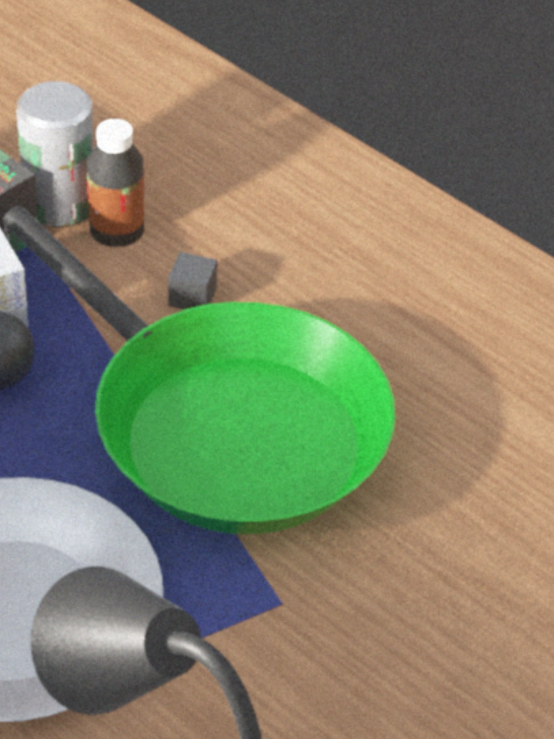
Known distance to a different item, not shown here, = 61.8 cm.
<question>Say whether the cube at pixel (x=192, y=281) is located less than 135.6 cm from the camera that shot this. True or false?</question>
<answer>False</answer>
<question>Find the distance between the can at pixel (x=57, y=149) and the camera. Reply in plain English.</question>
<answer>167.6 cm or so.</answer>
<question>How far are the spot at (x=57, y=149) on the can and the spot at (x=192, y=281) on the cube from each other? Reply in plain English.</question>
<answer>My estimate is 16.8 cm.</answer>
